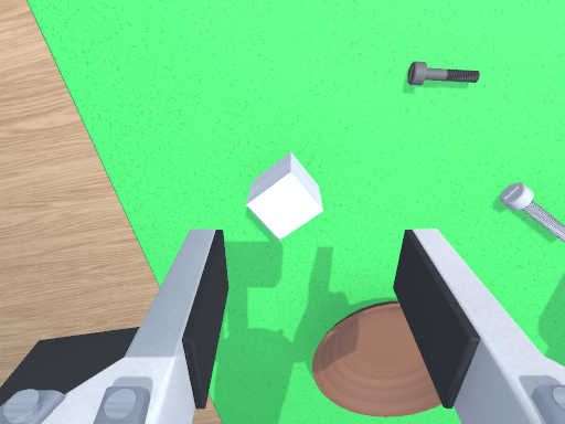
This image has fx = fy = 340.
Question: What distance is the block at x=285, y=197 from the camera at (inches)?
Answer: 7

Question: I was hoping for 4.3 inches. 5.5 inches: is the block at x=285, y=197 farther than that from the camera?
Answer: yes

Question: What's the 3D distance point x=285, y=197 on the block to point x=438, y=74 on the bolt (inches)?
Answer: 4

